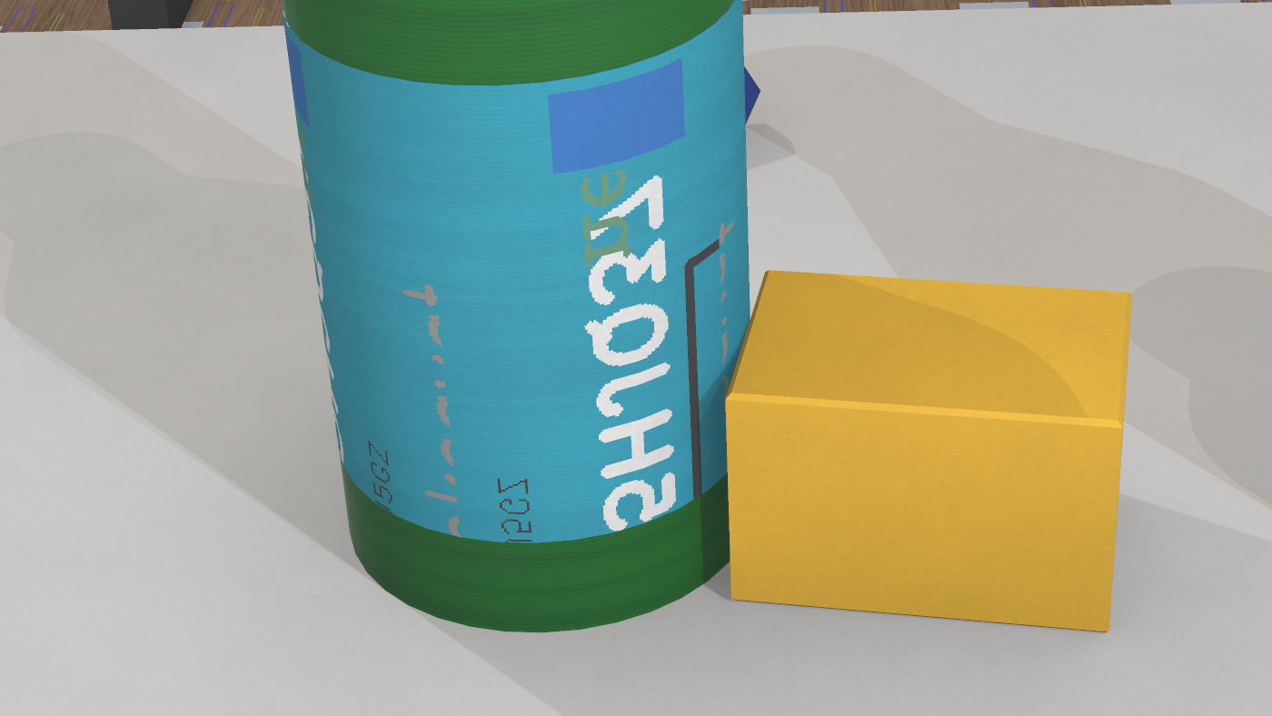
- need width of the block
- 2 inches.
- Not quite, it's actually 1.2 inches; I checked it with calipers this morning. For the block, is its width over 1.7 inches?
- No.
